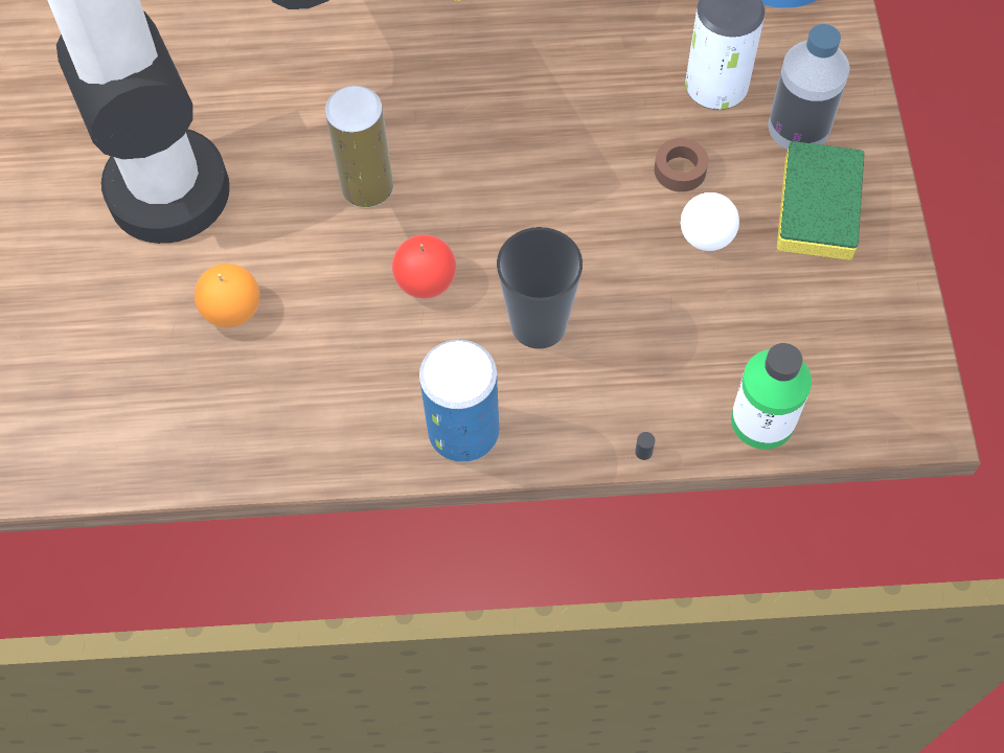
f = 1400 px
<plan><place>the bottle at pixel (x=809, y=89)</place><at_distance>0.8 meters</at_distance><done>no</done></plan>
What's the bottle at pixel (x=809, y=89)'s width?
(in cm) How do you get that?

Distance from the camera ≈ 135.8 cm
Edge pixels: (779, 79), (841, 95)
Size in pixels = √((841 − 779)² + (95 − 79)²) = 64 px
Physical size = distance from the camera × size in pixels / focal length = 135.8 × 64 / 1400 = 6.2 cm
